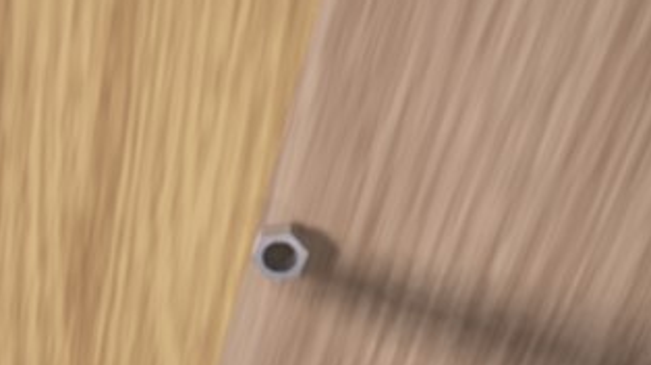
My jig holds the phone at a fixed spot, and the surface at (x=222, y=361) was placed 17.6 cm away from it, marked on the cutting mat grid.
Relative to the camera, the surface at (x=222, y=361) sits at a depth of 17.6 cm.
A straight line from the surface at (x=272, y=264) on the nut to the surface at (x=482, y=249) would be 4.1 cm long.
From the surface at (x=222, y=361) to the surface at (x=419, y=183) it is 5.6 cm.
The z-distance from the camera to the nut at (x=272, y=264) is 16.4 cm.
